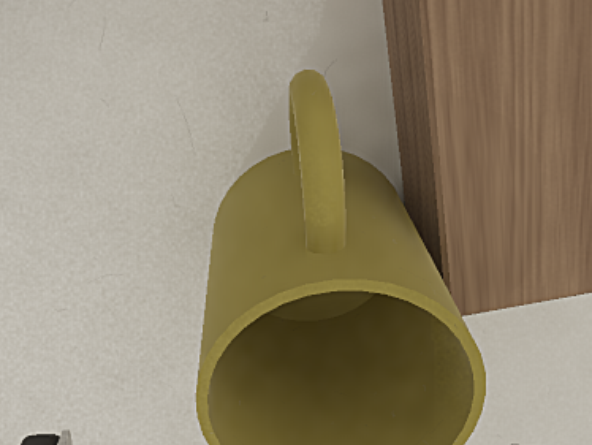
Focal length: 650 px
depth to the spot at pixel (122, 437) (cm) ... 28.6
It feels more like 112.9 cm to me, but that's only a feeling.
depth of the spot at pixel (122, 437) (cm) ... 28.6
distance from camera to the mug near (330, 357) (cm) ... 23.8
